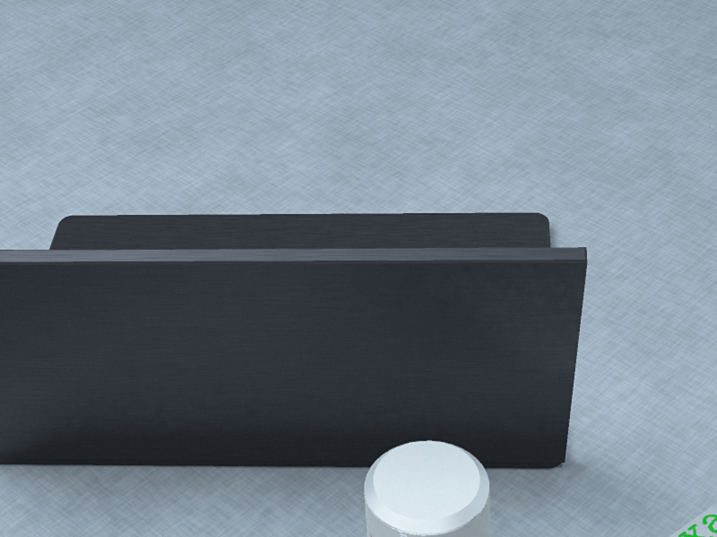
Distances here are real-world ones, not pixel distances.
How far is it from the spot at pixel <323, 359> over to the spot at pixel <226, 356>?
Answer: 0.047m.
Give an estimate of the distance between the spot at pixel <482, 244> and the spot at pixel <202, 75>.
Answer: 0.316m.
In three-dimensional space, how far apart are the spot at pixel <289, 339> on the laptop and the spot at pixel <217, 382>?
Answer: 0.059m.
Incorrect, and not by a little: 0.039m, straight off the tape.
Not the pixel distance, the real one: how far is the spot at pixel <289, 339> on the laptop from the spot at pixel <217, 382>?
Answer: 0.039m.
